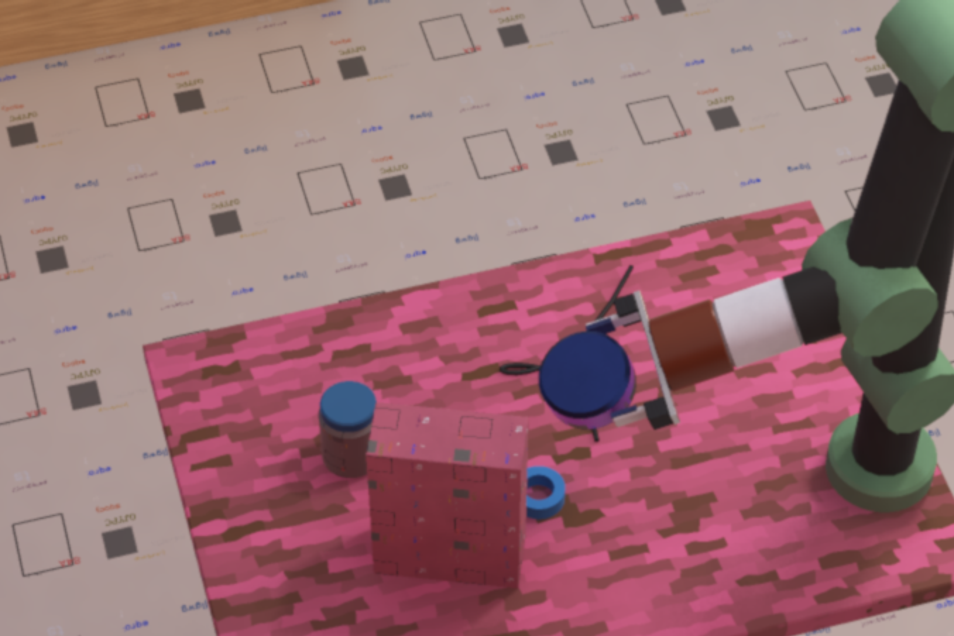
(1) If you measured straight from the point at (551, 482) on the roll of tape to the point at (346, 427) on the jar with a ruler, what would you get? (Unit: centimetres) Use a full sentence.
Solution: The 3D distance between the point at (551, 482) on the roll of tape and the point at (346, 427) on the jar comes to 22 centimetres.
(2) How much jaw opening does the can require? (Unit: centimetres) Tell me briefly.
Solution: The can has a width of 8 centimetres.
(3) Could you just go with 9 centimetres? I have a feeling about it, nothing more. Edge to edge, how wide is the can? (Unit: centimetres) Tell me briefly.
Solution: For the can, the width is 8 centimetres.
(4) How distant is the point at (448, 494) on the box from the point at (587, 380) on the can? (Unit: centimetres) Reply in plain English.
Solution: Straight-line distance, the point at (587, 380) on the can to the point at (448, 494) on the box: 24 centimetres.
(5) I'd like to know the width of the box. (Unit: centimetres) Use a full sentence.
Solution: The physical width of the box comes out to 15 centimetres.
